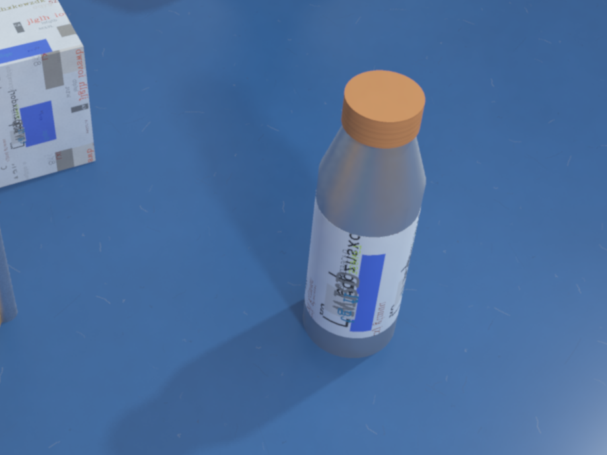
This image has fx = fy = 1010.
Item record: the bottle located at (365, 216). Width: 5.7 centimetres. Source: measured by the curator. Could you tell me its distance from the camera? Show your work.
Physical size = 5.7 cm, as given
Endpoints: (314, 208), (417, 220)
Size in pixels = sqrt((417 - 314)**2 + (220 - 208)**2) = 104 px
Depth = focal length * physical size / size in pixels = 1010 * 5.7 / 104 = 55.4 cm
